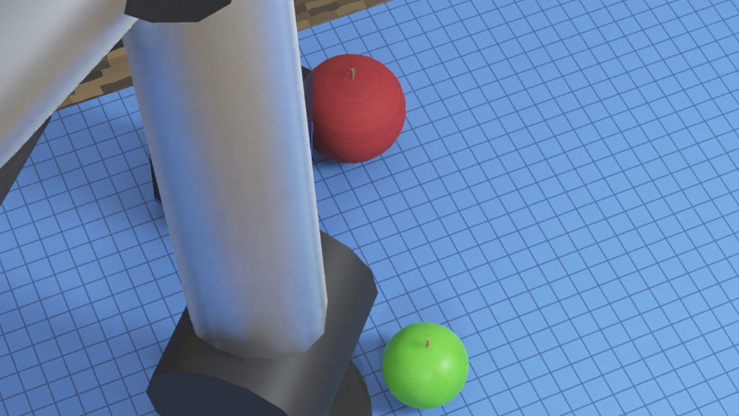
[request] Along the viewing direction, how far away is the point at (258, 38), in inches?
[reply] Relative to the camera, the point at (258, 38) sits at a depth of 30.8 inches.
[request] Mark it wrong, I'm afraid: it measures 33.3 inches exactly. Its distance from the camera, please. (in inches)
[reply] Relative to the camera, the point at (258, 38) sits at a depth of 33.3 inches.
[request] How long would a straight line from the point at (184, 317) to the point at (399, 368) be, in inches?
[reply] Taking depth into account, the point at (184, 317) and the point at (399, 368) are 7.7 inches apart.
